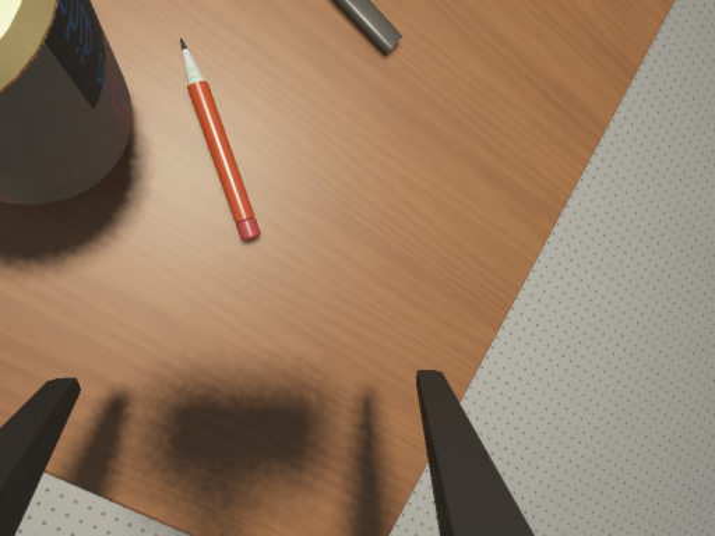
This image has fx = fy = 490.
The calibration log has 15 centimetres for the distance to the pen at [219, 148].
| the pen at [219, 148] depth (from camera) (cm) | 15 |
